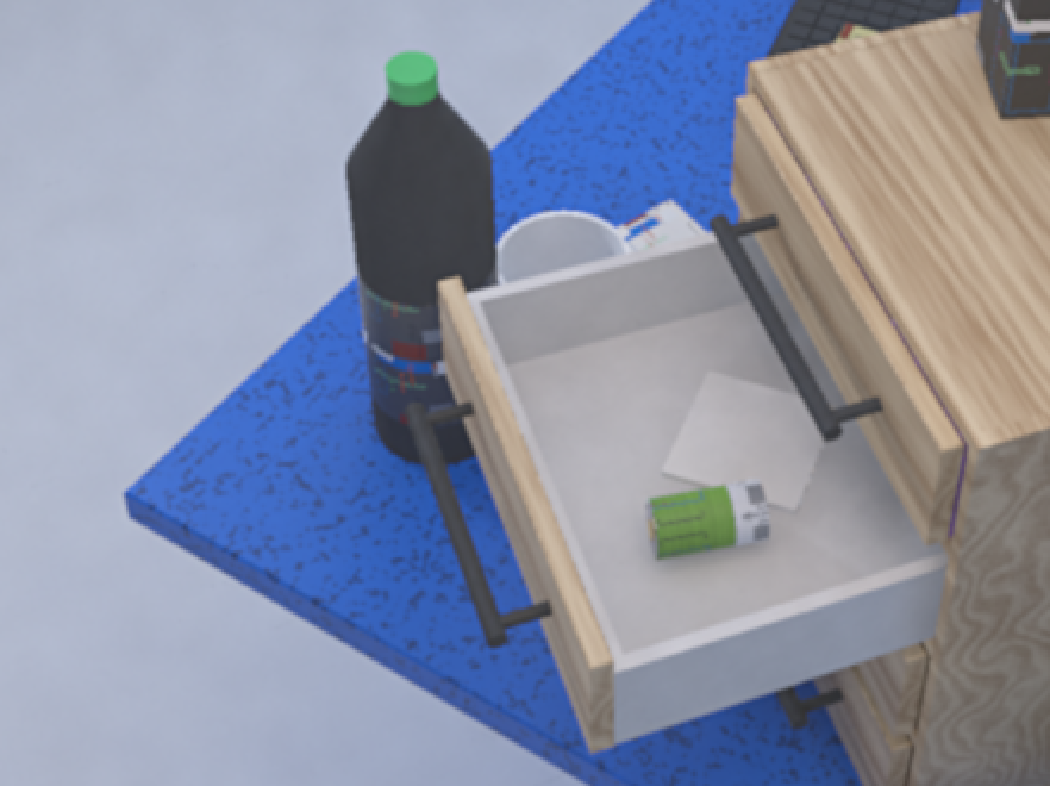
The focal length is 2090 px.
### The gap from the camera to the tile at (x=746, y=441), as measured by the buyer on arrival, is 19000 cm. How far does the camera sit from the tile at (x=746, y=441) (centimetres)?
I think there's been a mix-up: it looks like 117.8 cm, not 19000 cm.

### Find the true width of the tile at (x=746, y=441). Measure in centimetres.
7.7 cm

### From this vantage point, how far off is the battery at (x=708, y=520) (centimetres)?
110.5 cm

